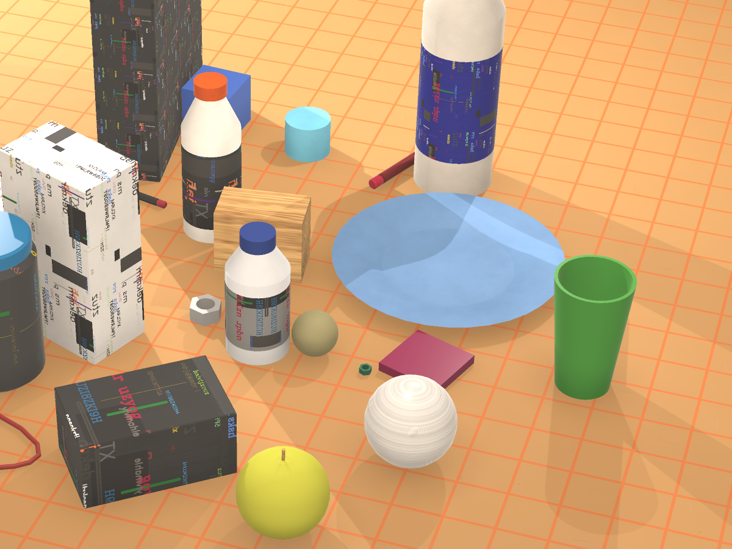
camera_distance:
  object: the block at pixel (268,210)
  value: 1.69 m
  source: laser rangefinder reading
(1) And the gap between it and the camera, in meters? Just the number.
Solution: 1.69
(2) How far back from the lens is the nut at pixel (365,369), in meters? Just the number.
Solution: 1.62
